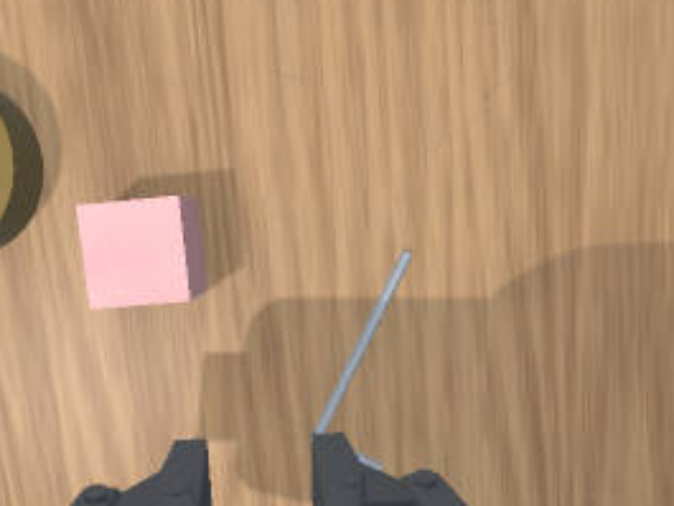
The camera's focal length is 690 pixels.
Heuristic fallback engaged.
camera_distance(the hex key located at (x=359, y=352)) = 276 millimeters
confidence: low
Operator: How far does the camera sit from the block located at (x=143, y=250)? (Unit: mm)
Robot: Approximately 167 millimeters.
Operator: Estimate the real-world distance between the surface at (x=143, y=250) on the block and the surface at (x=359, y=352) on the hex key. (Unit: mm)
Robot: Approximately 66 millimeters.
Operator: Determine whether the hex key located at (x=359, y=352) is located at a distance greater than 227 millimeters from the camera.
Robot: Nope.
